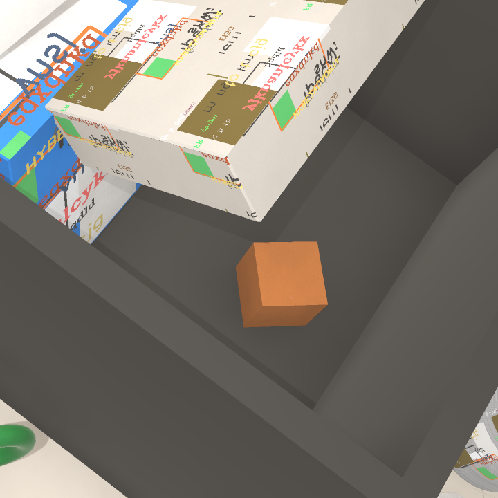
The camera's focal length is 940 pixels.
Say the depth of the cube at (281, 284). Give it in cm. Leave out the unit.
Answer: 51.3
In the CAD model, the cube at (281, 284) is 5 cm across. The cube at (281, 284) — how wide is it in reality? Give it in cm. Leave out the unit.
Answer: 5
